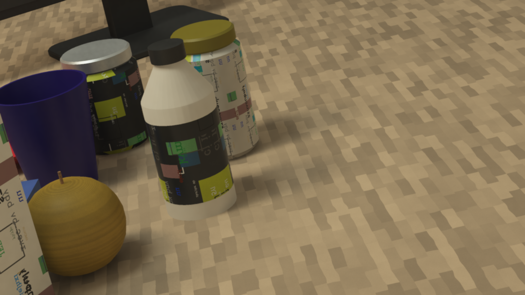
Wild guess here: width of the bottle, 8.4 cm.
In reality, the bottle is 6.1 cm wide.
